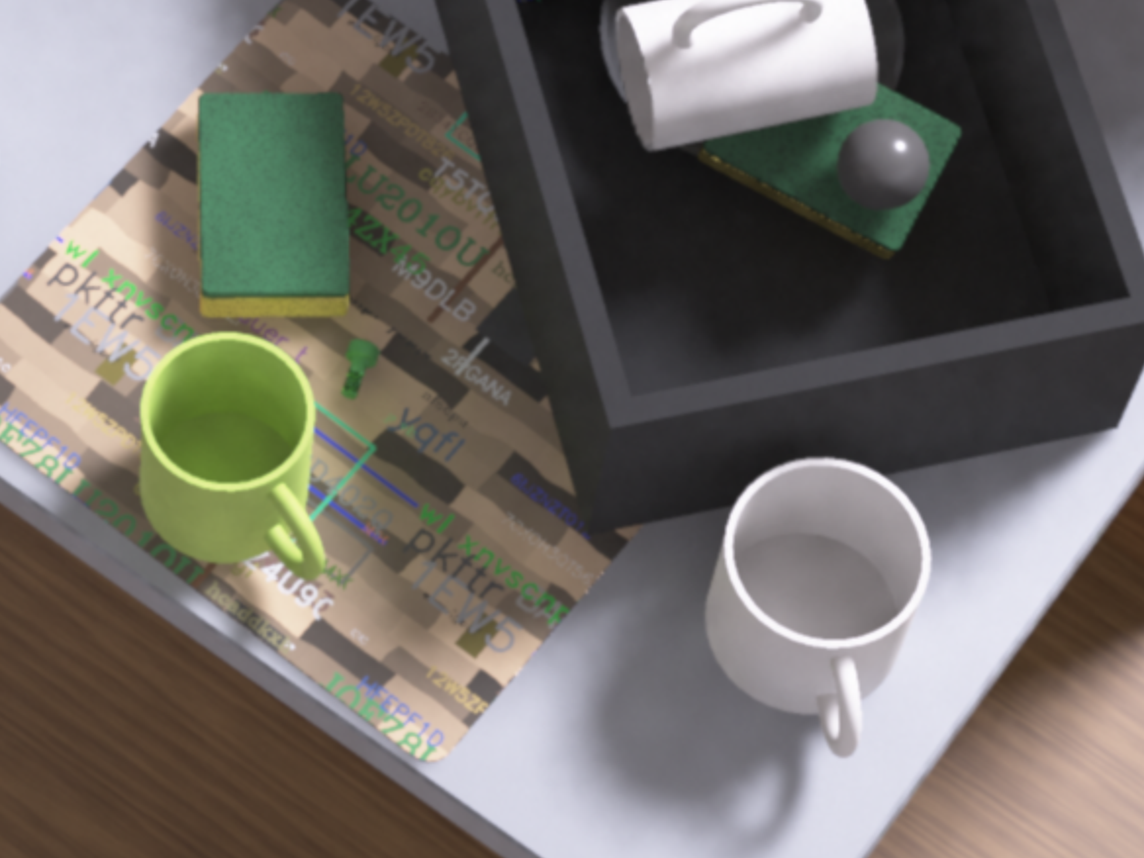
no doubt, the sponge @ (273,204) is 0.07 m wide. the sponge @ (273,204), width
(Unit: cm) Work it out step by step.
Physical span = 7.0 cm (given)
There's nothing to calculate: the width is 7.0 cm.
